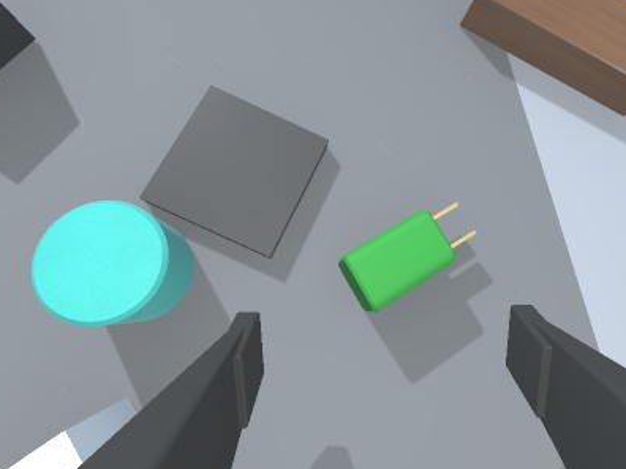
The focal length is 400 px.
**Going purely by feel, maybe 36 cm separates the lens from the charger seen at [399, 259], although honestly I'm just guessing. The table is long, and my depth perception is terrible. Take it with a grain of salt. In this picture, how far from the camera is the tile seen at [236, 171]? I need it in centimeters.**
It's roughly 16 cm from the lens.

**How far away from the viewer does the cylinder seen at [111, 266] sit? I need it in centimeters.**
Approximately 13 cm.

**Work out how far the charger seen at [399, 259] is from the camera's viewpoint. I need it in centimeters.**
Its depth is about 14 cm.

